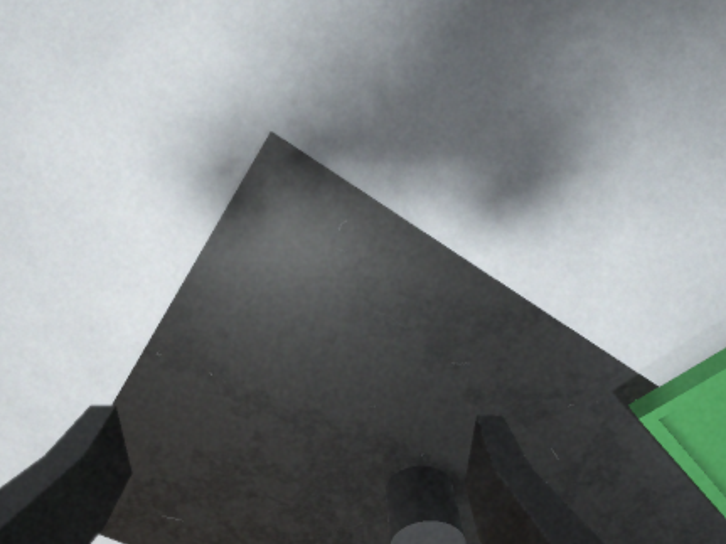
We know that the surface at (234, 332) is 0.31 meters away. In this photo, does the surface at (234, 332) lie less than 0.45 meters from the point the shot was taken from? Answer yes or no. yes
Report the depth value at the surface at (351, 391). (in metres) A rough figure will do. 0.33
